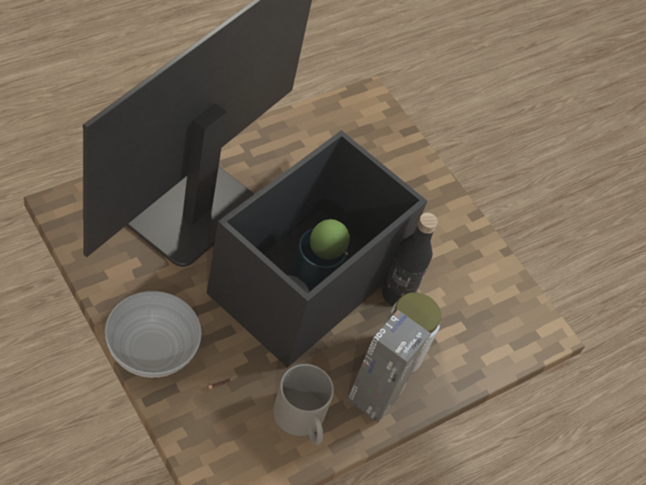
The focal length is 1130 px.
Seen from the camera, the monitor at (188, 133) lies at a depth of 6.1 feet.
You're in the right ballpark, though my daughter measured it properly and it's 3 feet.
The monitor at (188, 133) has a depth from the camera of 3 feet.
